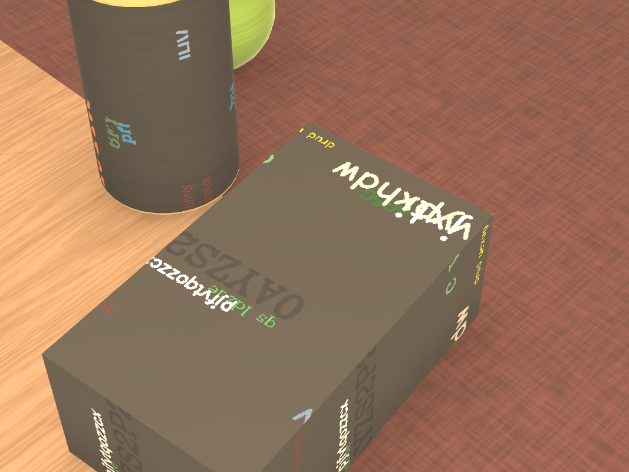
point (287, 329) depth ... 402mm.
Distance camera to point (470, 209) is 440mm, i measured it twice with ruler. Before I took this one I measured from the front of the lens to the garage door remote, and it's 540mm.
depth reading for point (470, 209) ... 440mm.
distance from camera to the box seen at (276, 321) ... 402mm.
